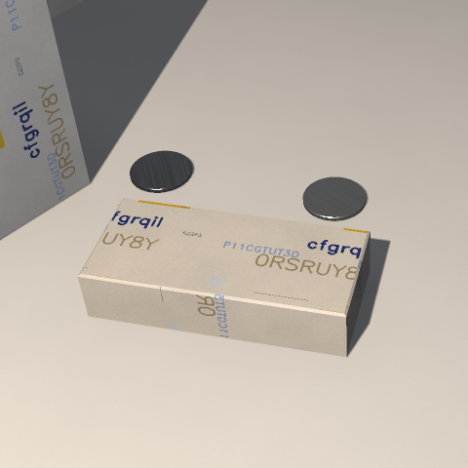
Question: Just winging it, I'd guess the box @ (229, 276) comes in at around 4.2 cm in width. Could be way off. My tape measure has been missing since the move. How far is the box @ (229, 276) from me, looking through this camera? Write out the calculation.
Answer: True span ≈ 4.5 cm
Edge pixels: (214, 336), (233, 212)
Span in the image = sqrt((233 - 214)^2 + (336 - 212)^2) = 125 px
Focal length ≈ 960 px
Distance from the camera = focal length * true span / span in the image = 960 * 4.5 / 125 = 34.6 cm
